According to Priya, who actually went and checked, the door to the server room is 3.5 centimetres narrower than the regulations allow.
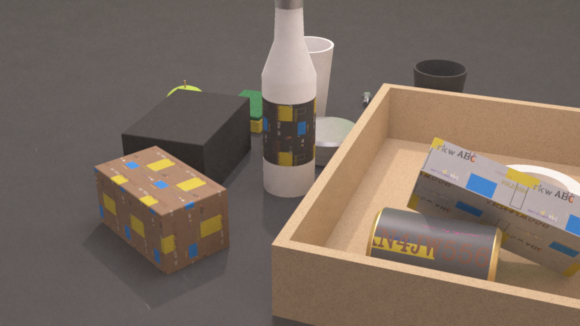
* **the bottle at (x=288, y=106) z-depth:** 77 centimetres
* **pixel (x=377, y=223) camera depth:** 63.4 centimetres
